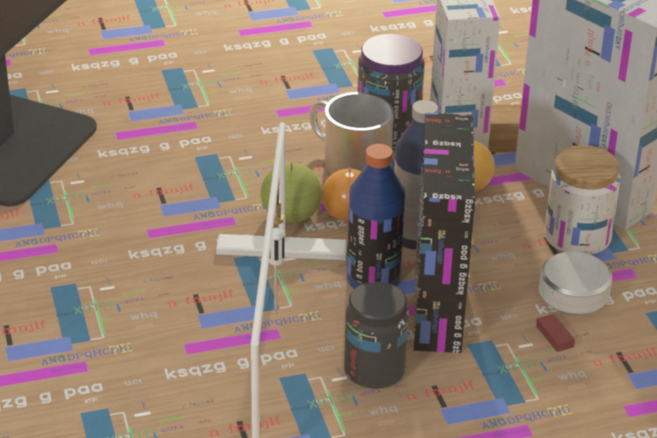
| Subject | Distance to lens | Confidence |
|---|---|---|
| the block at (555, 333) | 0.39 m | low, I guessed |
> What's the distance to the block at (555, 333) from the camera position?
1.95 m
